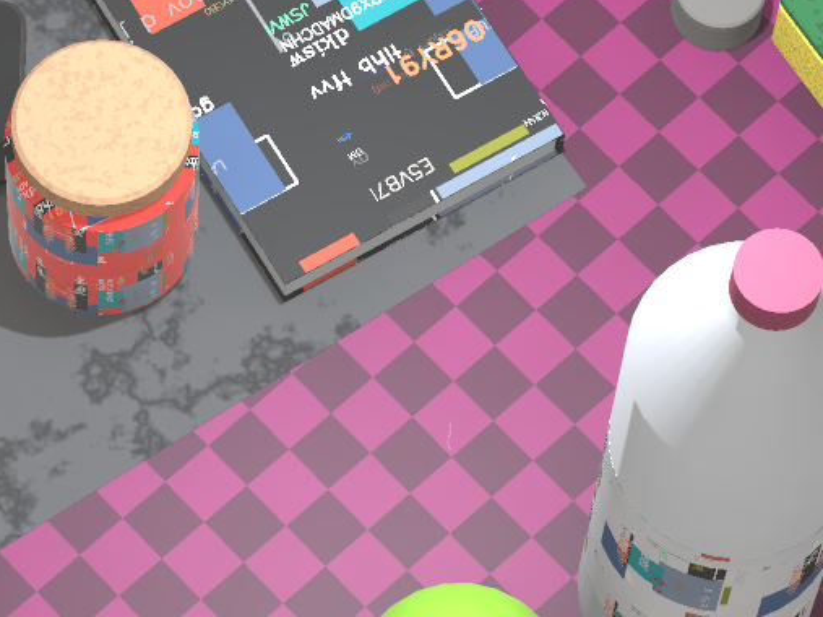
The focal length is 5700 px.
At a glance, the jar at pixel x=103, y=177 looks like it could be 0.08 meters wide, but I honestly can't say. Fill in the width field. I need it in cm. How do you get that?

Depth ≈ 213.3 cm
Opposite edges: (7, 177), (198, 177)
Span in pixels = 198 − 7 = 191 px
True span = depth × span in pixels ÷ focal length = 213.3 × 191 ÷ 5700 = 7.1 cm
